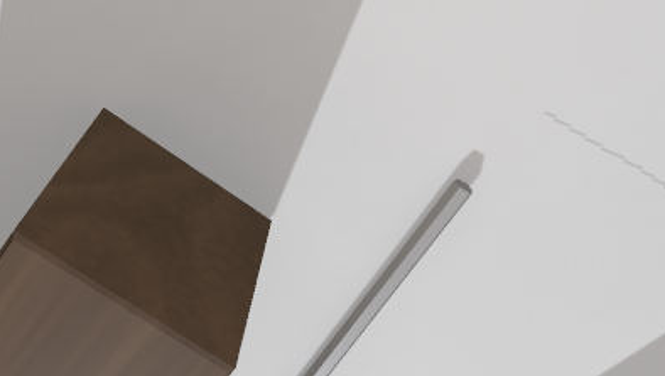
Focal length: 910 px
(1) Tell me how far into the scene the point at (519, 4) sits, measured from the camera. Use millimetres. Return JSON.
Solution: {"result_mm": 133}
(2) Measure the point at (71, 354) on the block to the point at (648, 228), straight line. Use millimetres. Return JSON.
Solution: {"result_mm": 92}
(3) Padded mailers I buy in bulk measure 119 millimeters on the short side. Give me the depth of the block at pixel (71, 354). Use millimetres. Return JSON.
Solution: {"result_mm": 119}
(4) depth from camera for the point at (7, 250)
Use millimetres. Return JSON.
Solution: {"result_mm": 111}
